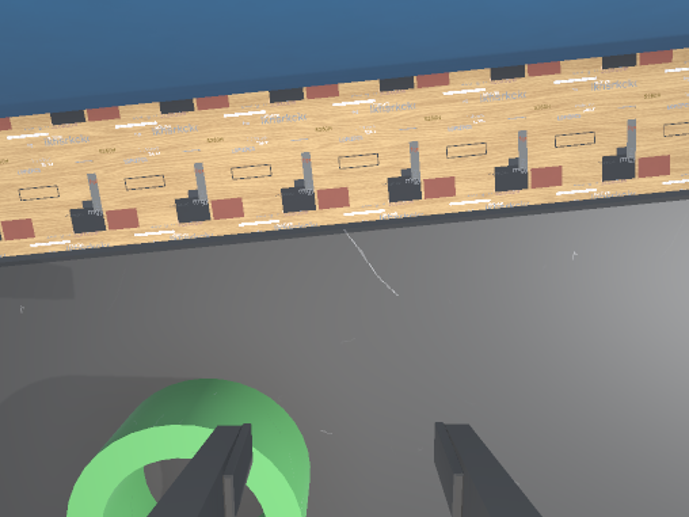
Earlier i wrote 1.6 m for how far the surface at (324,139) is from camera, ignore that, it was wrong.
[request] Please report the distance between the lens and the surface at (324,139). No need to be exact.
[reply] 0.88 m
